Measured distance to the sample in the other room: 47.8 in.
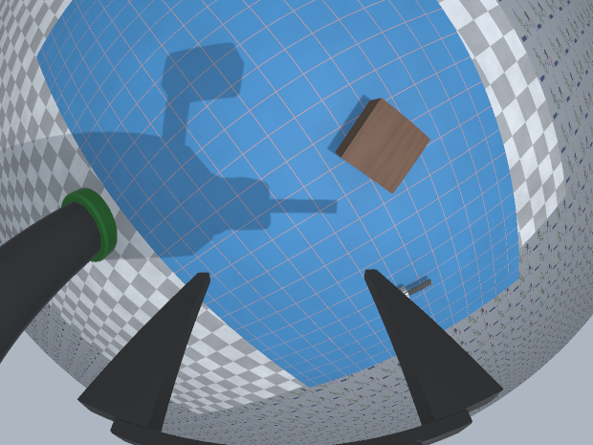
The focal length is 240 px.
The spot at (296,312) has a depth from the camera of 10.3 in.
